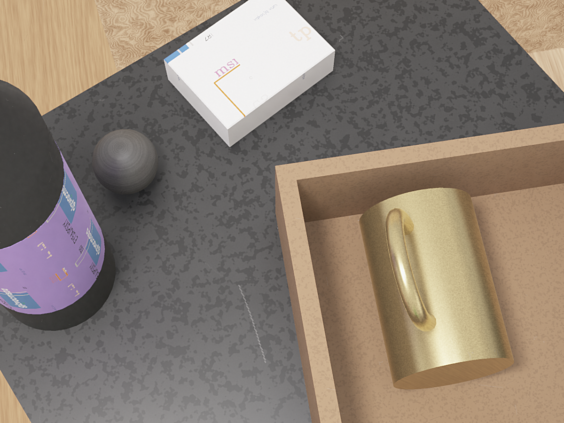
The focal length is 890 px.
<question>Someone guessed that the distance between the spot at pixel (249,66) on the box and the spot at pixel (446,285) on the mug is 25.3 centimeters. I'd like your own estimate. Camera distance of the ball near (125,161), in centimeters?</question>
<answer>The camera is 56.4 centimeters from the ball near (125,161).</answer>
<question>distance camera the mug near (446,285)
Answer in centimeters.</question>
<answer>About 50 centimeters from the camera.</answer>
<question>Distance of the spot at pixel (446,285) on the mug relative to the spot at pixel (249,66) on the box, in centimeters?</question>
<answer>Estimated: 20.8 centimeters.</answer>
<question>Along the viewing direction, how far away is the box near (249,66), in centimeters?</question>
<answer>Around 60.5 centimeters.</answer>
